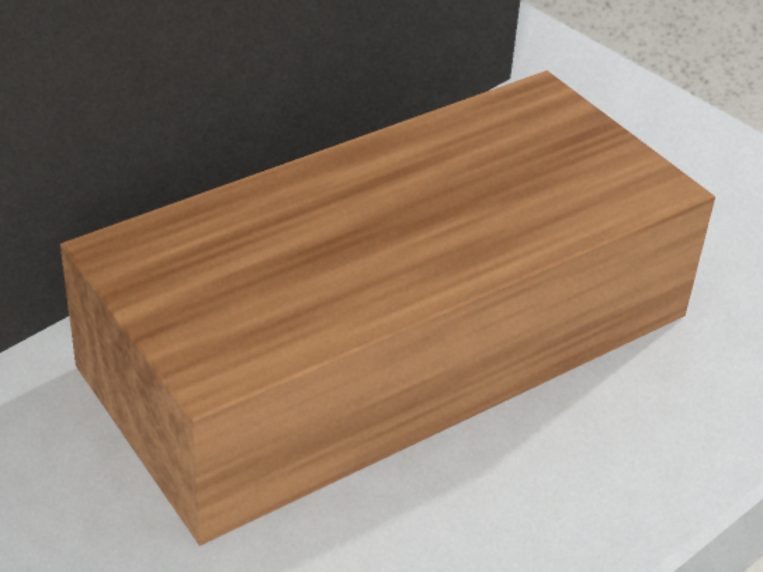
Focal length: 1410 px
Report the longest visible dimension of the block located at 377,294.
I'd say 12.8 centimeters.
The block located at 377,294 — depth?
26.7 centimeters.
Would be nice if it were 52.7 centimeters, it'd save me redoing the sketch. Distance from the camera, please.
That's 26.7 centimeters.
